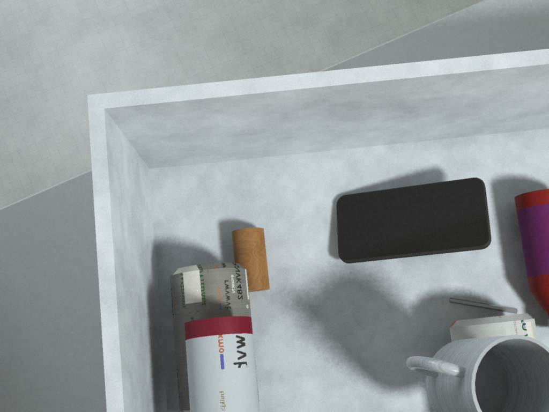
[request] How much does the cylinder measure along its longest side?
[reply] Probably 2.6in.
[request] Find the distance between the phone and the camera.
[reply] It's 30.4in away.
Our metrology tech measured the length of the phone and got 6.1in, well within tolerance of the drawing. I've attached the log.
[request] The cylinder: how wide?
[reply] 1.3in wide.
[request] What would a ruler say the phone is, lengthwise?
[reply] Based on your figure, 6.1in.
